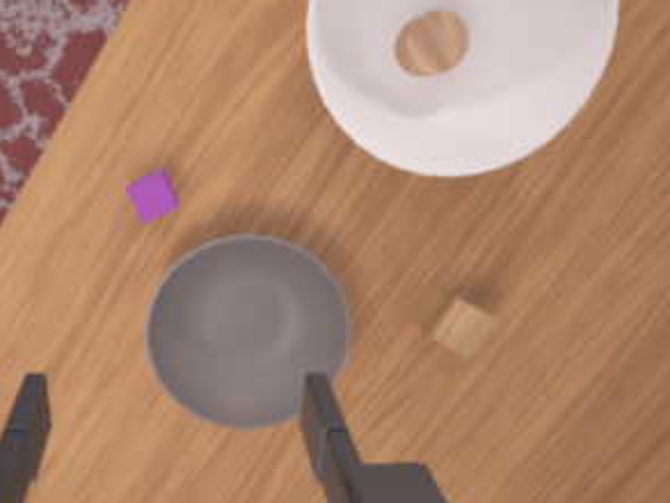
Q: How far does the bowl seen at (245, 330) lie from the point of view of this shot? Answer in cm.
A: 44.2 centimetres.
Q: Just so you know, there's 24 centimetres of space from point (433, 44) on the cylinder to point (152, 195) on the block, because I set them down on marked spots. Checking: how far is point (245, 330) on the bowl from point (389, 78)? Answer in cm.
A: 24 centimetres.
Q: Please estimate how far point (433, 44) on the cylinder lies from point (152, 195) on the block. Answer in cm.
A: 24 centimetres.
